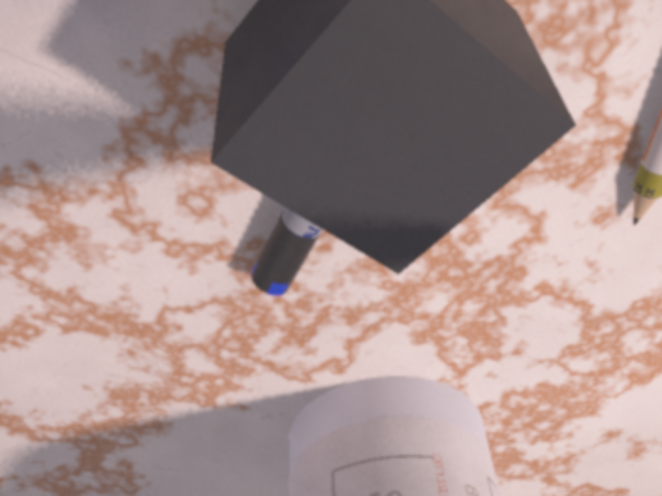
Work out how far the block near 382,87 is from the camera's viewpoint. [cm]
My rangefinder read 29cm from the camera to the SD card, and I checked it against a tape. approximately 11.4cm
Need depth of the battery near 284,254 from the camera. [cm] approximately 17.8cm
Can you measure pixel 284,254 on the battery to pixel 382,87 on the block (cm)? approximately 7.2cm
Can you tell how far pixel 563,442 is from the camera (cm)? approximately 25.7cm
